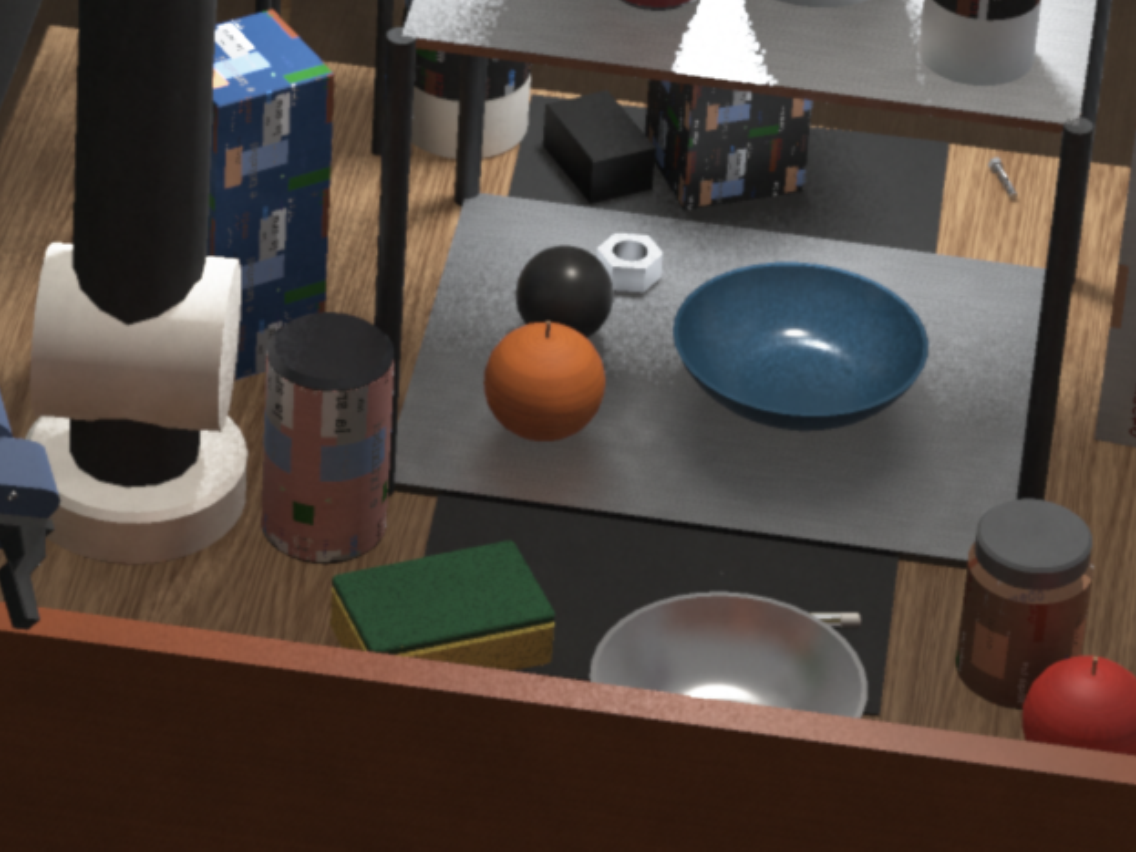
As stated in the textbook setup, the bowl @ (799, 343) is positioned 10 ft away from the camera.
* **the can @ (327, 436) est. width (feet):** 0.2
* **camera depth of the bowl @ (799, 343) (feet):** 10
